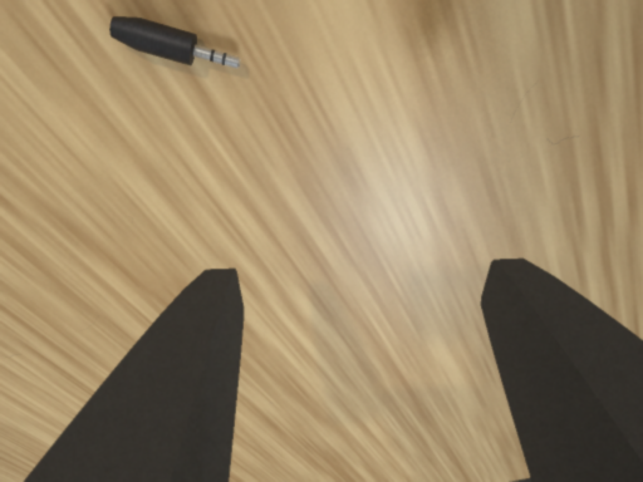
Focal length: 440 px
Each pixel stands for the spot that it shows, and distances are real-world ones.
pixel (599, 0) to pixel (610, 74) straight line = 24 mm
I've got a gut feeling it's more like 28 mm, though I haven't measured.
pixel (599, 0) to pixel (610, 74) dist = 24 mm
